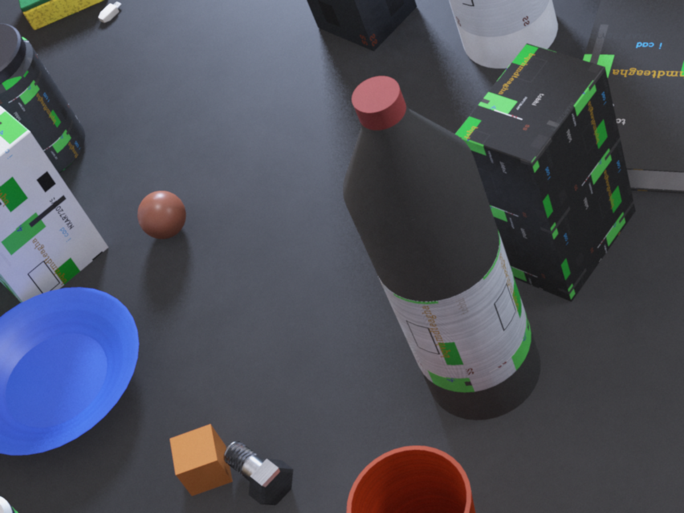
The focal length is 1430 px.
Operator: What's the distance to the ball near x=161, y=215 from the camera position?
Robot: ~124.9 centimeters.
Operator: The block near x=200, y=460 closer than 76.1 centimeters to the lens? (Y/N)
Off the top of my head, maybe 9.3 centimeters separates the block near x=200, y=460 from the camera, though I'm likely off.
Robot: N.
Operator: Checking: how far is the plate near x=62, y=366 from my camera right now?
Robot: ~121.9 centimeters.
